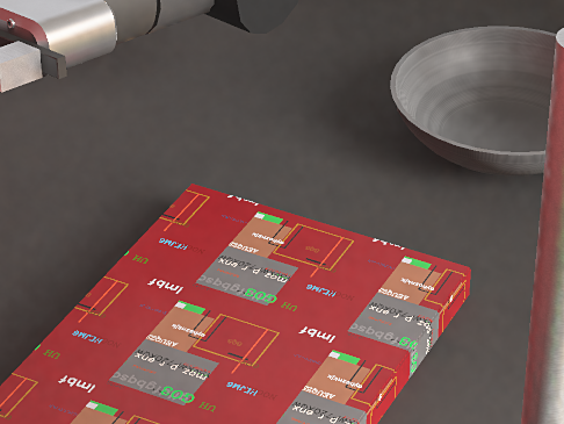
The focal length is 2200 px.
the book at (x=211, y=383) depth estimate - 1088 mm
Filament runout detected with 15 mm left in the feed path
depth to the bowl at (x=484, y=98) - 1322 mm
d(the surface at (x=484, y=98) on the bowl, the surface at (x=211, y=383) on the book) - 321 mm
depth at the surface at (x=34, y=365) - 1099 mm
